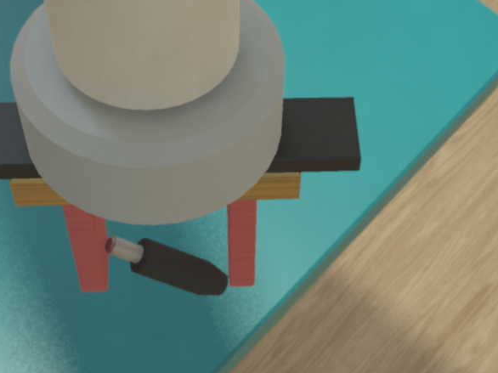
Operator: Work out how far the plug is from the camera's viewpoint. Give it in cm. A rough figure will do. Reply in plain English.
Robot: Around 33 cm.
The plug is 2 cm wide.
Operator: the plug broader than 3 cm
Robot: no
